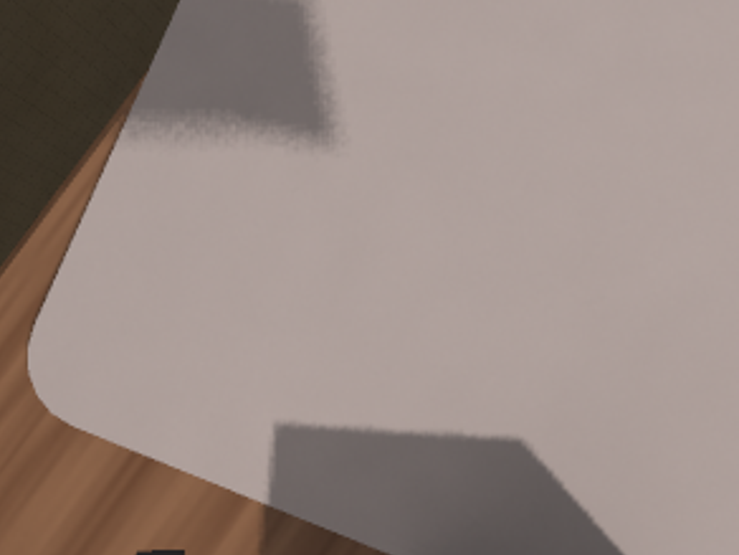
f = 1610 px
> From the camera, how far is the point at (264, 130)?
0.264 m
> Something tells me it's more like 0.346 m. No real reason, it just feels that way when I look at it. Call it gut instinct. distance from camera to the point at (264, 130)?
0.264 m
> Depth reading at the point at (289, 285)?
0.26 m
